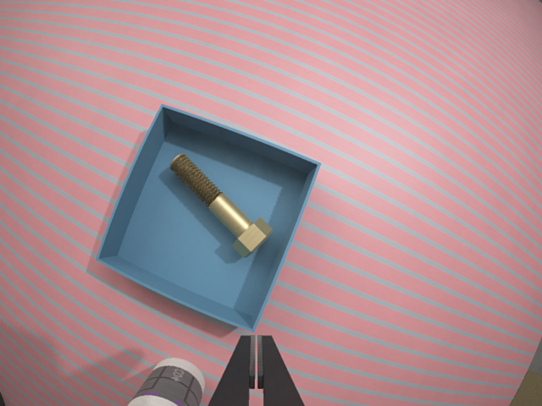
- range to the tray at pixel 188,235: 202 mm.
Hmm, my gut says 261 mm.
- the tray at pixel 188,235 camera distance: 202 mm.
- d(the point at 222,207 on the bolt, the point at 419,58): 255 mm.
